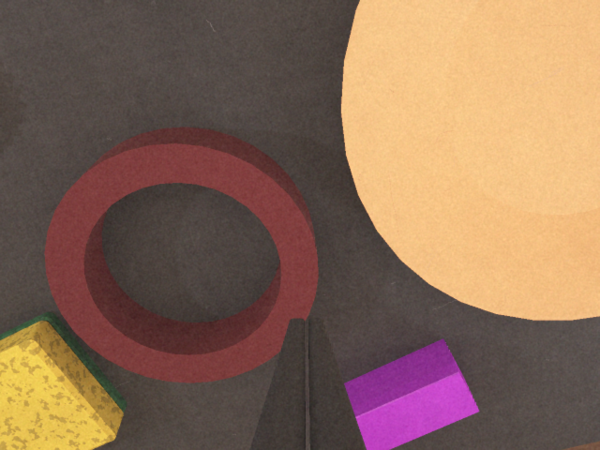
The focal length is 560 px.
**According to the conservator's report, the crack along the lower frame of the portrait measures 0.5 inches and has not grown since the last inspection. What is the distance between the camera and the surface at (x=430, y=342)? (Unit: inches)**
About 10.4 inches.

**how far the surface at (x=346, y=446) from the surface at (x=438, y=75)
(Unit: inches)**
Roughly 6.2 inches.

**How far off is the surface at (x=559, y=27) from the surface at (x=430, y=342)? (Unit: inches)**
Around 5.7 inches.

